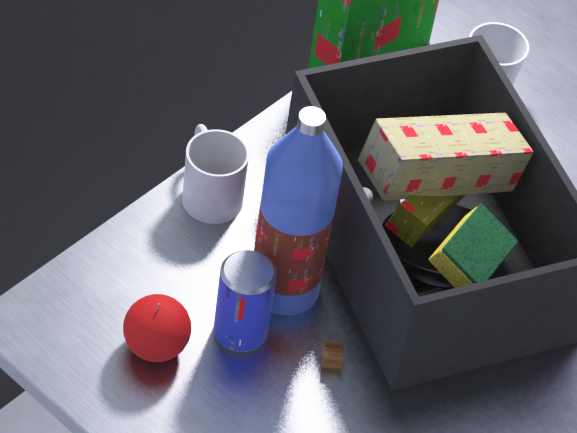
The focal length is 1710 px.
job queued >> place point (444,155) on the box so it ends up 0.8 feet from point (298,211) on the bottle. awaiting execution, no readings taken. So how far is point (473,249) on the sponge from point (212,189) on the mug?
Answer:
1.1 feet
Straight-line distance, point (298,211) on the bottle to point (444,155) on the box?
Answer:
0.7 feet
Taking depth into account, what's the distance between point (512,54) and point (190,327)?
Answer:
2.1 feet
